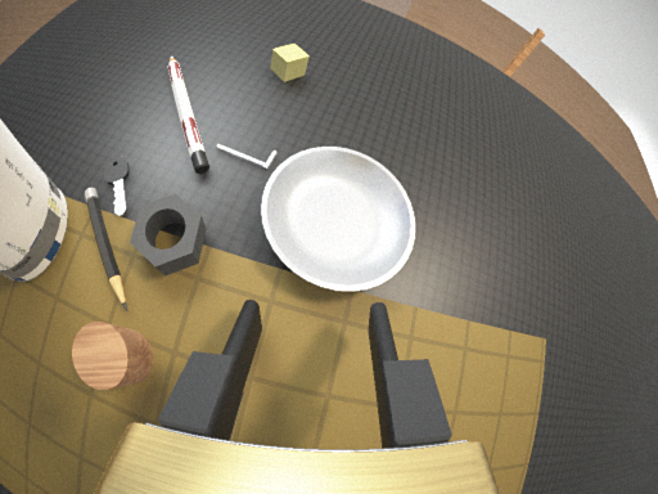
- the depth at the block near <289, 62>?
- approx. 217 mm
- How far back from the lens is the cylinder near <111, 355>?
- approx. 107 mm
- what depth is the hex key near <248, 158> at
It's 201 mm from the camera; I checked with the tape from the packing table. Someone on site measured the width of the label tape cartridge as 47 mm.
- 201 mm
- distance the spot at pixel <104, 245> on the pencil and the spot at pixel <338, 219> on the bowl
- approx. 153 mm
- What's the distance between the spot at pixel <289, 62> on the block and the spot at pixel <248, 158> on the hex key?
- approx. 98 mm
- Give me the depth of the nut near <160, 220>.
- approx. 164 mm
